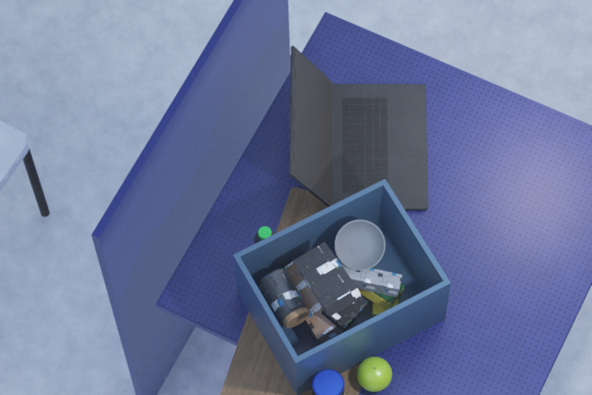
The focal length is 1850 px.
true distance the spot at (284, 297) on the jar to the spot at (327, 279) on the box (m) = 0.13
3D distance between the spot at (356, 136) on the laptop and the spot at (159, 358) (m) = 0.98
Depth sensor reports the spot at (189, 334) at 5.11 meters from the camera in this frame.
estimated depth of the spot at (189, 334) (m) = 5.11
